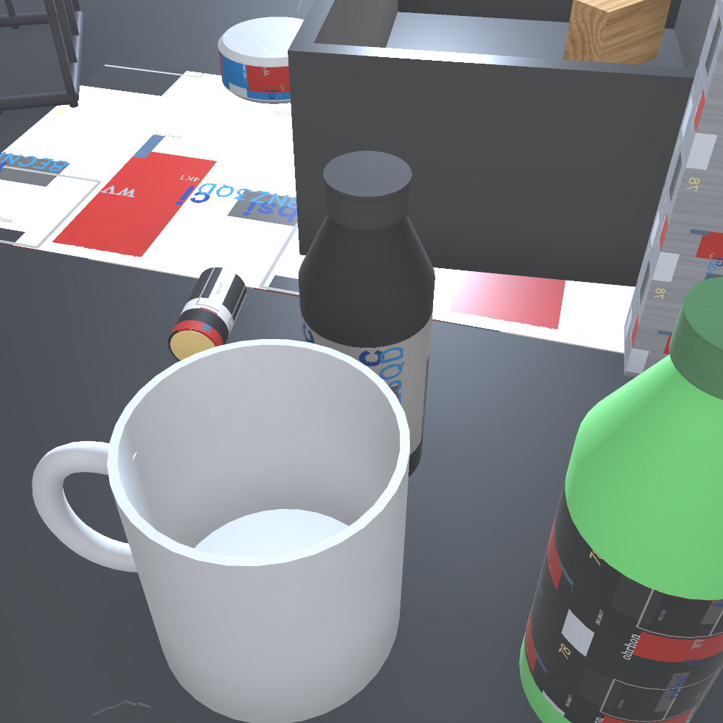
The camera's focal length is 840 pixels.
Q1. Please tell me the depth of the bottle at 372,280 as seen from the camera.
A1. 29.1cm or so.

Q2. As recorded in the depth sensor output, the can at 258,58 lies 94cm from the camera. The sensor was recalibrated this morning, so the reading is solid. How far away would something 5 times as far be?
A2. That comes to 470cm.

